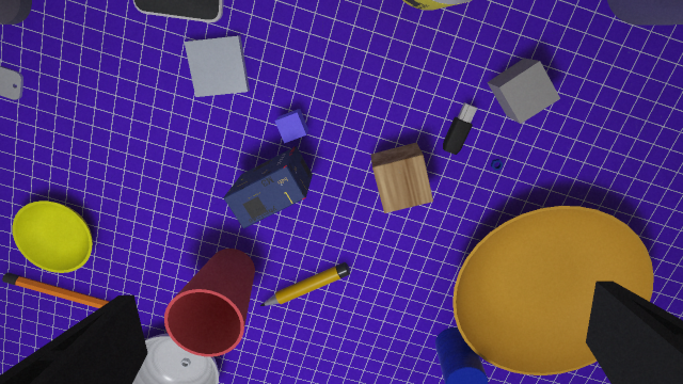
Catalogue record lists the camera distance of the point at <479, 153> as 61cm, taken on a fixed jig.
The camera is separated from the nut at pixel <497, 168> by 61cm.
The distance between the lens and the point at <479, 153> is 61cm.
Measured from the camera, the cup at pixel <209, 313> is 63cm away.
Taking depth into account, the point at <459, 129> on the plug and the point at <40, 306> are 69cm apart.
